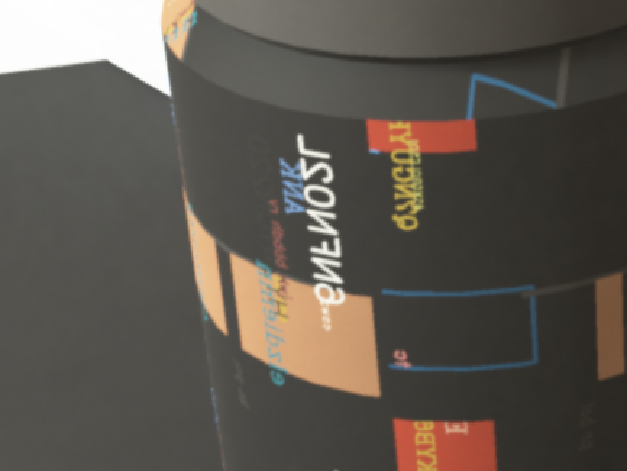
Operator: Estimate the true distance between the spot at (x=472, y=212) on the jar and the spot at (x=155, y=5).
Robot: Around 23.2 cm
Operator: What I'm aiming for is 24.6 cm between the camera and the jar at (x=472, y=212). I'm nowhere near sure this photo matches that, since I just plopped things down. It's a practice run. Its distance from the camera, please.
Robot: Around 26 cm
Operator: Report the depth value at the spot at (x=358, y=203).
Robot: Around 26.2 cm
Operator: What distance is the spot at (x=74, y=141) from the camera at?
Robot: Around 47.5 cm
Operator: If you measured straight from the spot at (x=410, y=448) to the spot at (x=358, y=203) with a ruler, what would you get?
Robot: Around 3.7 cm
